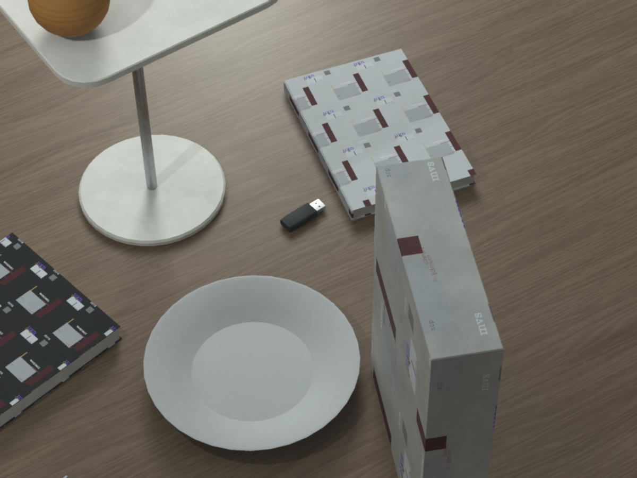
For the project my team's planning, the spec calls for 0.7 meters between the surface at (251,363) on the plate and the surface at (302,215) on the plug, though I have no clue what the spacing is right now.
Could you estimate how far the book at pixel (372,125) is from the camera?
Around 1.74 meters.

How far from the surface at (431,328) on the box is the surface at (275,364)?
~0.35 meters

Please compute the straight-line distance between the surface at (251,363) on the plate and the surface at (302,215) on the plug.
The distance is about 0.18 meters.

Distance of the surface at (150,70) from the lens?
Around 1.82 meters.

